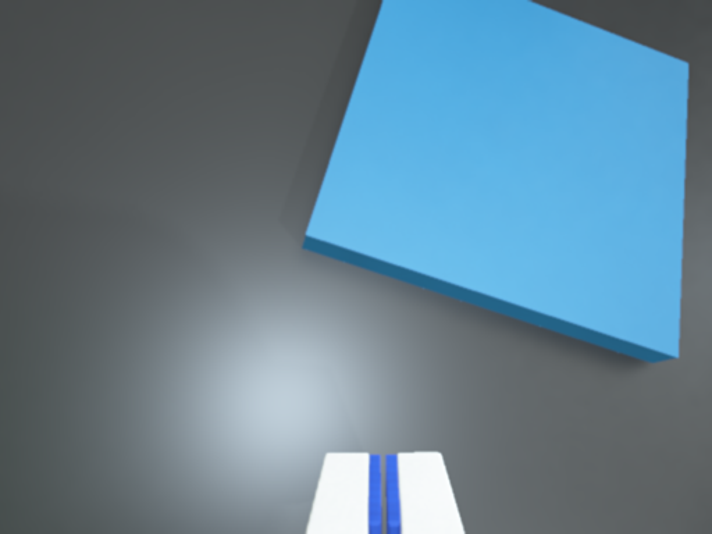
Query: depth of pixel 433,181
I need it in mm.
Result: 136 mm.
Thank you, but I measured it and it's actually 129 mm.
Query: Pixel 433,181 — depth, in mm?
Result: That's given as 129 mm.
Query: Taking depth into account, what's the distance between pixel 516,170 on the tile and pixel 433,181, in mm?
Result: I get 23 mm.
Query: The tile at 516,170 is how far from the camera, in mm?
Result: 135 mm from the camera.
